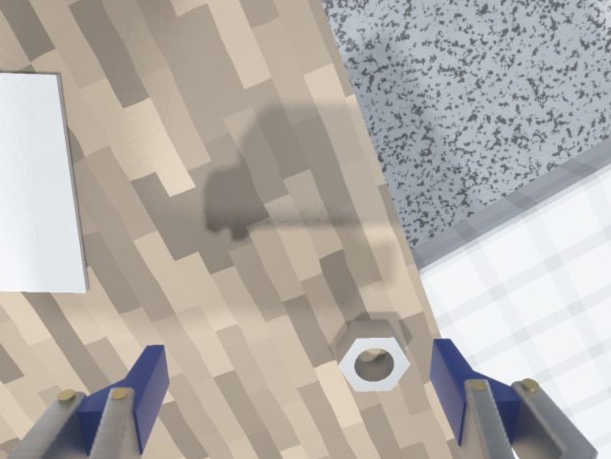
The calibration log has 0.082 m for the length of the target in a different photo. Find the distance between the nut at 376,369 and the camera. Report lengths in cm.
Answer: Depth: 25 centimeters.
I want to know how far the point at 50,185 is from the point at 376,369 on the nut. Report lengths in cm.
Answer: Around 18.5 centimeters.
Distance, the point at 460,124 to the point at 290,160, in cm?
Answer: About 74.4 centimeters.
